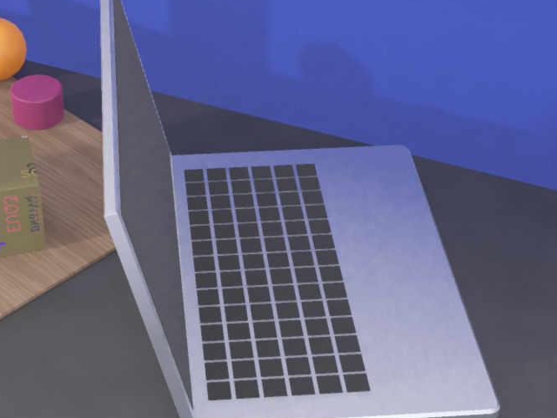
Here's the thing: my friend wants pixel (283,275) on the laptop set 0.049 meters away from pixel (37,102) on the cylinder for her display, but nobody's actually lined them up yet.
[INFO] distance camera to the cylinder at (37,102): 1.103 meters.
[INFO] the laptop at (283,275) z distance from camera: 0.963 meters.
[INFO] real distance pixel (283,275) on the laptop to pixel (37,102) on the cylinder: 0.295 meters.
